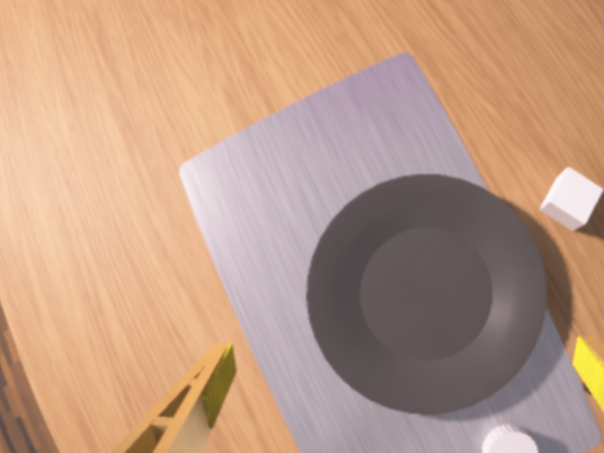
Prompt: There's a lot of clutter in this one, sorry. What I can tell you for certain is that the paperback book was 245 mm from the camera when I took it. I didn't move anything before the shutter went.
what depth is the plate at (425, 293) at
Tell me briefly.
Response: It's roughly 375 mm from the lens.

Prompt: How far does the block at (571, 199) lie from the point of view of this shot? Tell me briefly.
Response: Estimated at 334 mm.

